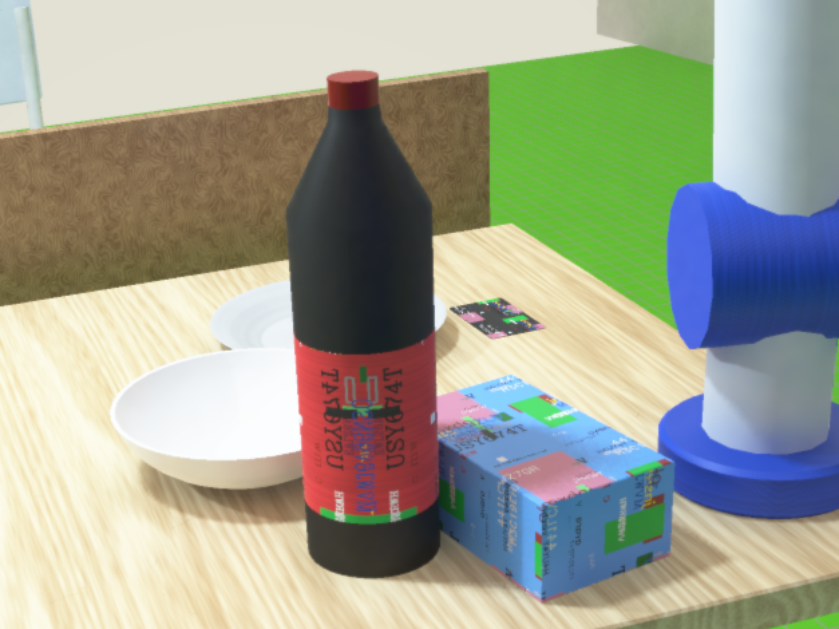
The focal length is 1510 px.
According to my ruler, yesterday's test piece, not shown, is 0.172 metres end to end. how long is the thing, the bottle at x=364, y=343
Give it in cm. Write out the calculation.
Distance: about 91.4 cm
Opposite edges: (352, 71), (373, 577)
Size in the image = sqrt((373 - 352)^2 + (577 - 71)^2) = 506 px
Physical size = distance * size in the image / focal length = 91.4 * 506 / 1510 = 30.6 cm
